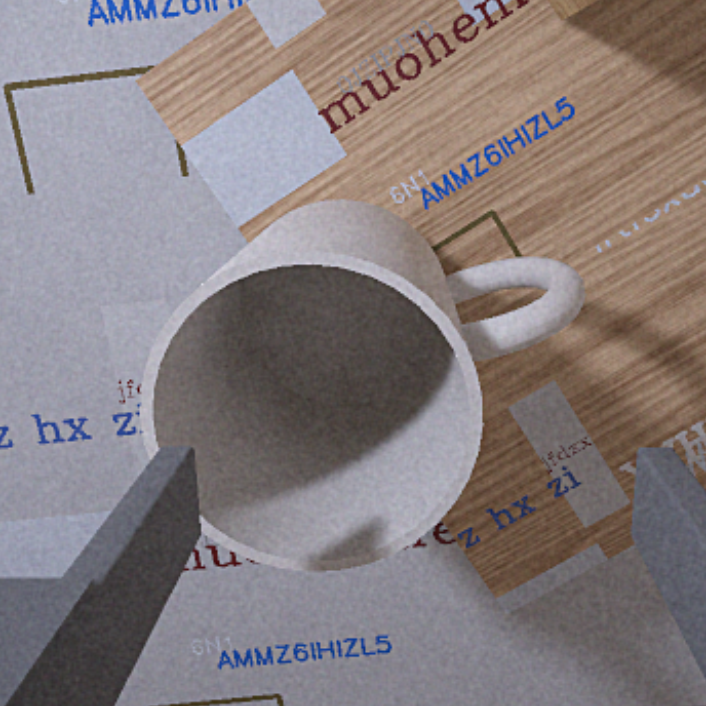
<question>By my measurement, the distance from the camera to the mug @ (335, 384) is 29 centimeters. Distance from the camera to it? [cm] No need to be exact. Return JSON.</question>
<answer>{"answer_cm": 29}</answer>
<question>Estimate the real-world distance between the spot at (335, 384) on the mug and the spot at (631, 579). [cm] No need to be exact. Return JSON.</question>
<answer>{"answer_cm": 15}</answer>
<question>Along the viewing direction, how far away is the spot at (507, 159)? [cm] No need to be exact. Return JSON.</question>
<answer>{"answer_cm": 27}</answer>
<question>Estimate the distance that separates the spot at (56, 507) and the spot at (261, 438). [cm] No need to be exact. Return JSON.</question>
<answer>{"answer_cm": 12}</answer>
